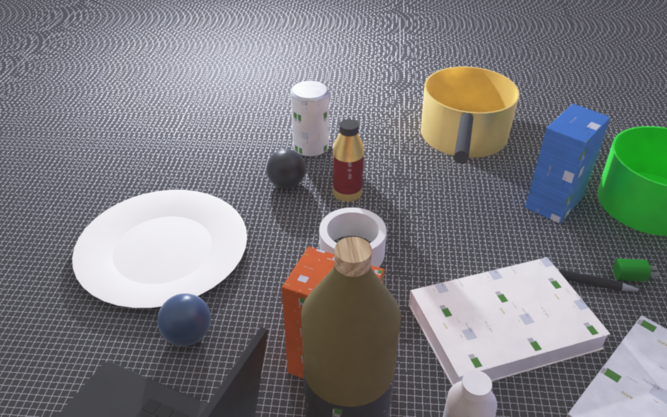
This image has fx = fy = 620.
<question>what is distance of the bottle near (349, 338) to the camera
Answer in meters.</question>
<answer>About 0.515 m.</answer>
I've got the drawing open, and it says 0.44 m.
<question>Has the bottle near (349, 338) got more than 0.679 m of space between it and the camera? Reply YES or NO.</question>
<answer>NO</answer>
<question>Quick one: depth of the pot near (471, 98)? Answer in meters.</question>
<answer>1.054 m.</answer>
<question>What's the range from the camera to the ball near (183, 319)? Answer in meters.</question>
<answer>That's 0.656 m.</answer>
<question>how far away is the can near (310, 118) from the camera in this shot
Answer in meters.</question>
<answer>0.917 m.</answer>
